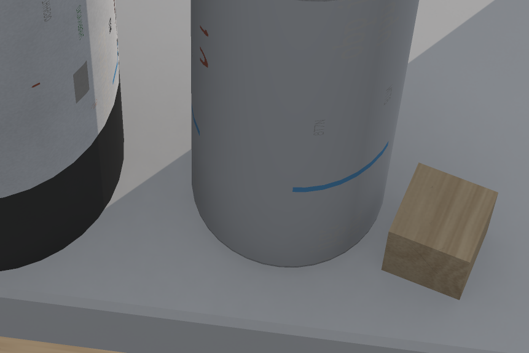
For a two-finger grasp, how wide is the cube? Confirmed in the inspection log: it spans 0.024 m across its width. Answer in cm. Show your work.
Physical size ~ 2.4 cm, as given
No estimate is needed, so the answer is 2.4 cm.
